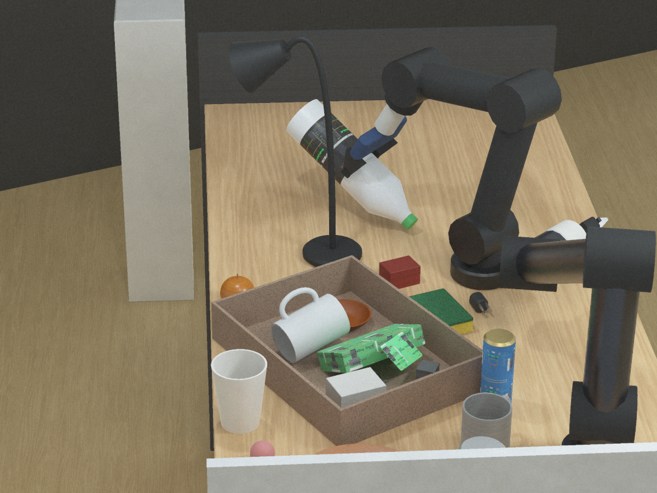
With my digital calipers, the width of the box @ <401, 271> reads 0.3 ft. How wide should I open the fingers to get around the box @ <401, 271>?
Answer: 0.3 ft
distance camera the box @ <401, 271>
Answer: 14.1 ft
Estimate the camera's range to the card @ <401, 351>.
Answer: 12.9 ft
